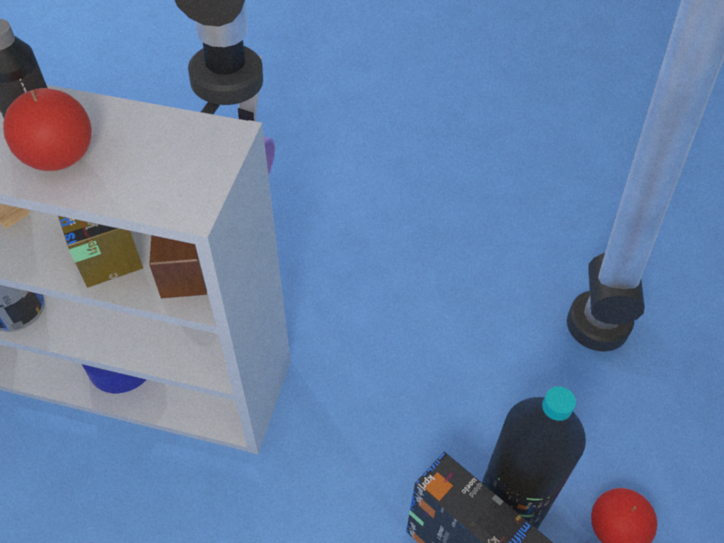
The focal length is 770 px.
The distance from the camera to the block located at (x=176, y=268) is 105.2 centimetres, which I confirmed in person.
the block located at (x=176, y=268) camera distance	105.2 centimetres
